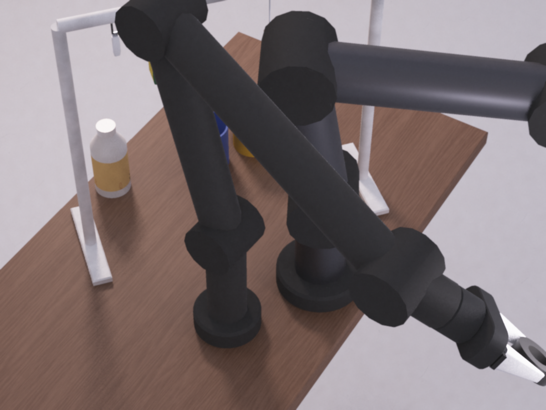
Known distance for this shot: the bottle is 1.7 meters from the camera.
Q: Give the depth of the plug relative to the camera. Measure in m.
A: About 1.45 meters
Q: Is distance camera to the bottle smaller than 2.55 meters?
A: Yes
